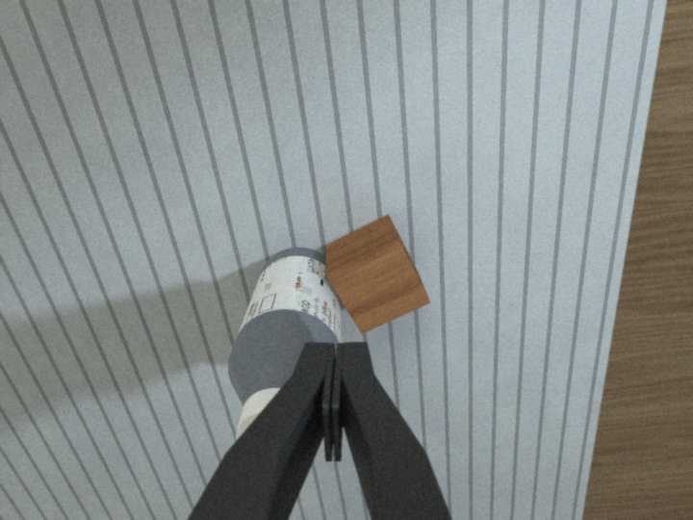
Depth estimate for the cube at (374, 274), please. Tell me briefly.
It's 24.1 centimeters away.
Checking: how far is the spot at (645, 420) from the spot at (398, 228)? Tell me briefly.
They're about 129.2 centimeters apart.
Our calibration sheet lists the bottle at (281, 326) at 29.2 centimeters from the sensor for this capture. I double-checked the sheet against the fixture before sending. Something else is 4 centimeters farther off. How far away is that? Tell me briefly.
It works out to 33.2 centimeters.
